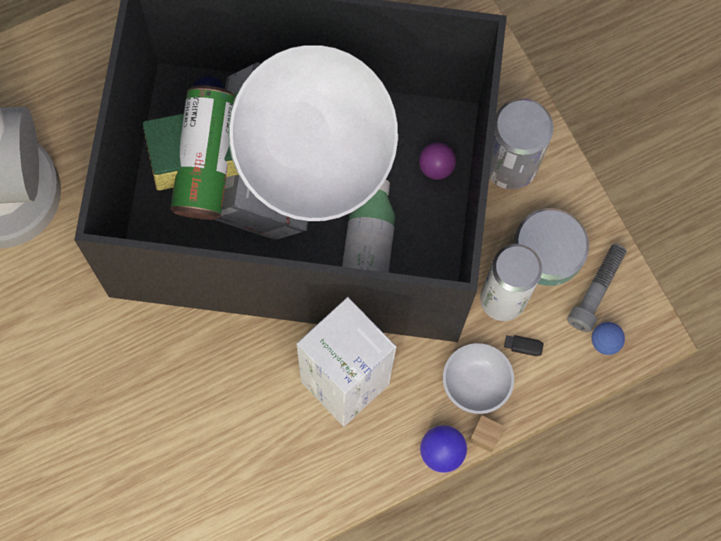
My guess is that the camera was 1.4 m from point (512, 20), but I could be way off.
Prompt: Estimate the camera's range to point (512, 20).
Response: ~2.6 m.

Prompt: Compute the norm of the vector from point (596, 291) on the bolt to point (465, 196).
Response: ~0.19 m.

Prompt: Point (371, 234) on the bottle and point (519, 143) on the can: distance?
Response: ~0.19 m.

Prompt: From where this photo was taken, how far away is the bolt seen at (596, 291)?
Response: ~1.57 m.

